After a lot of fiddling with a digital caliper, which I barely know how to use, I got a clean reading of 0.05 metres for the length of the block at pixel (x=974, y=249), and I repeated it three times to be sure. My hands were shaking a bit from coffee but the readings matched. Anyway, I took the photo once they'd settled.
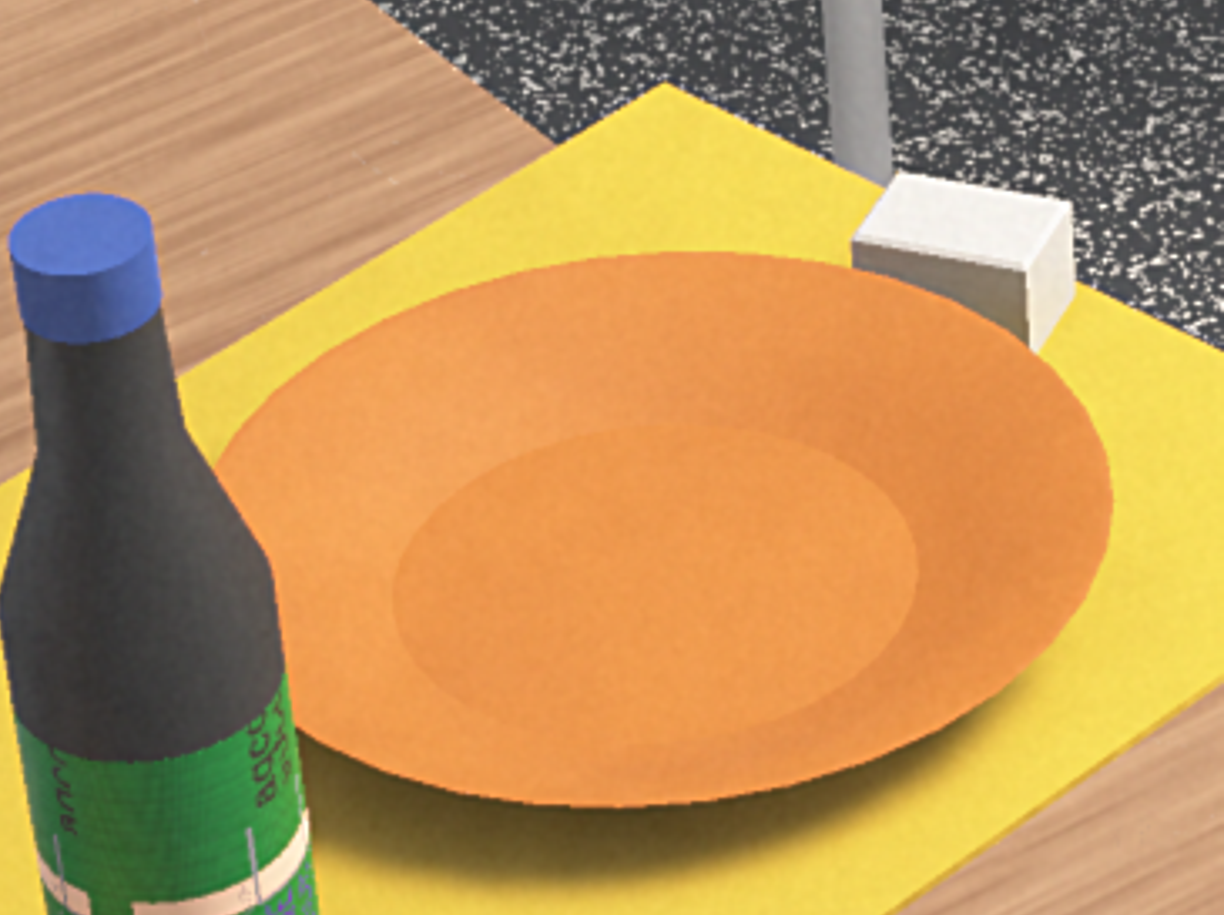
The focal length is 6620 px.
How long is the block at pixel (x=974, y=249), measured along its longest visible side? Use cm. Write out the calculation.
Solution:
Real size ≈ 5.0 cm, as given
Answer: 5.0 cm
